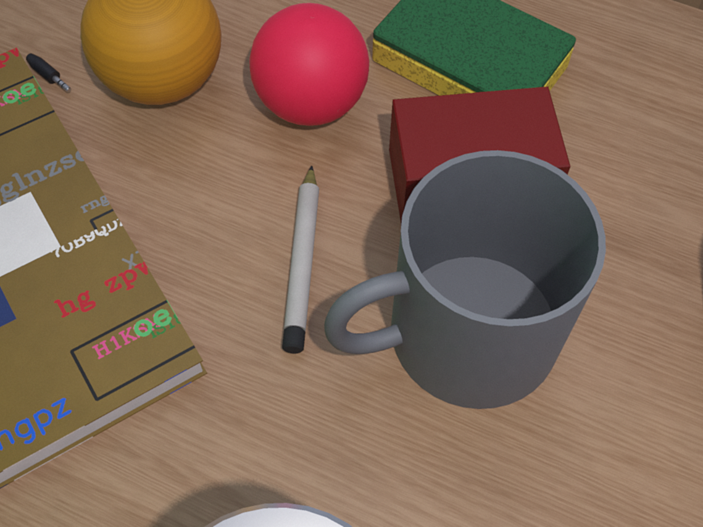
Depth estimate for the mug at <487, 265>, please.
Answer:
19 in
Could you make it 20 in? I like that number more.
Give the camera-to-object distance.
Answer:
19 in
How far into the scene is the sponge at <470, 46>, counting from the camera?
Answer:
20.8 in
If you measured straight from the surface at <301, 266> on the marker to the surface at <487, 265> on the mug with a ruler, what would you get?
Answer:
3.9 in
